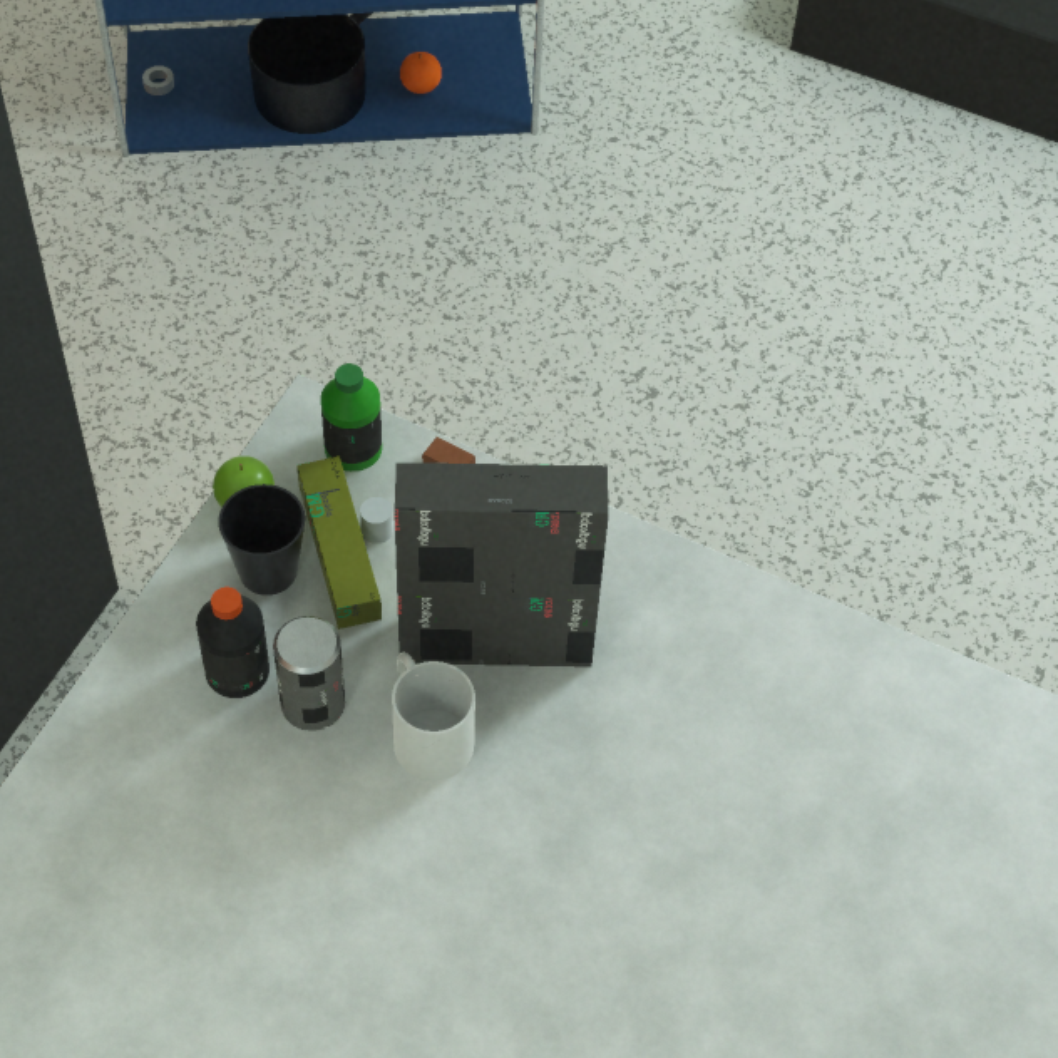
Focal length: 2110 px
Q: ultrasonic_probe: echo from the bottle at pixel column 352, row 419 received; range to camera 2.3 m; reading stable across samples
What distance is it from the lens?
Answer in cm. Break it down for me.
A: Distance = 230.0 cm (as stated)
No estimate is needed, so the answer is 230.0 cm.
